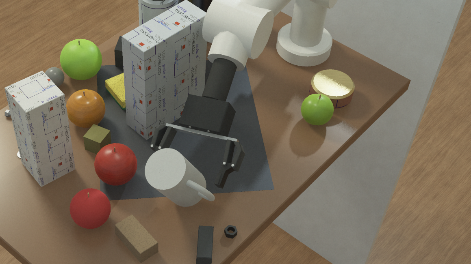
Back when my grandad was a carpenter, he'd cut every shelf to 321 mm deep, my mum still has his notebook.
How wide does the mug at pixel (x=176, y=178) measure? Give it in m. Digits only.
0.066
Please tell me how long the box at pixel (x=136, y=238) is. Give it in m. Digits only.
0.077
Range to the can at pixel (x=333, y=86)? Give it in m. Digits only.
1.421
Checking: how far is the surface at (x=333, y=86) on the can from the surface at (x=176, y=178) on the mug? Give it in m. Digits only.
0.442
